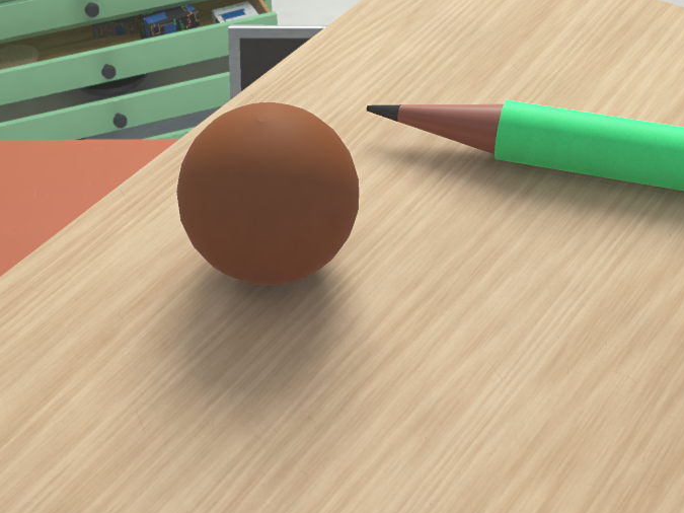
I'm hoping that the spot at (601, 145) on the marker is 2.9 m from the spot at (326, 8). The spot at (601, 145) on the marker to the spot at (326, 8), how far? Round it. Between the spot at (601, 145) on the marker and the spot at (326, 8), the distance is 2.52 m.
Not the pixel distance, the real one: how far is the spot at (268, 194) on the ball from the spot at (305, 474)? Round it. In the real scene, the spot at (268, 194) on the ball and the spot at (305, 474) are separated by 0.06 m, point to point.
